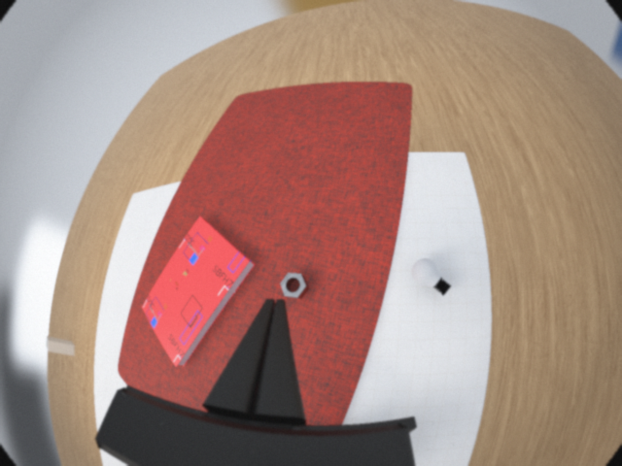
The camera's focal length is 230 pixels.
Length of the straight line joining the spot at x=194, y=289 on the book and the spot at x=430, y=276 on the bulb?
11 inches
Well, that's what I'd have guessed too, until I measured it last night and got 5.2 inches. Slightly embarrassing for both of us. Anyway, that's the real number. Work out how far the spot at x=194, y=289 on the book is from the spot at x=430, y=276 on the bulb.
5.2 inches
